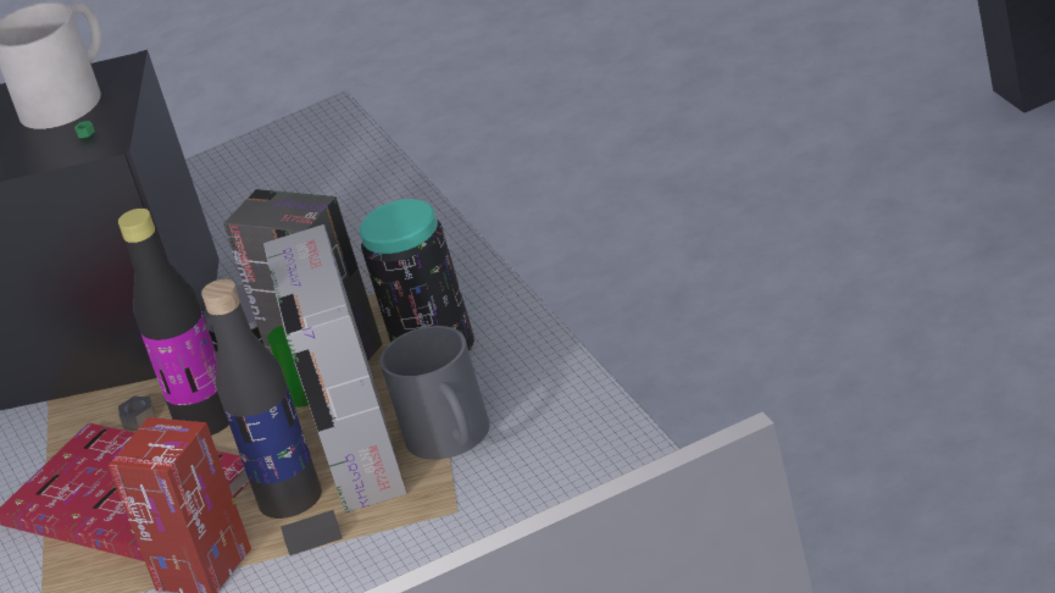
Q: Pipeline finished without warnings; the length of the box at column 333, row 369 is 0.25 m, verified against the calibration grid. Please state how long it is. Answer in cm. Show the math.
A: True size = 25.0 cm (your figure)
Answer: 25.0 cm
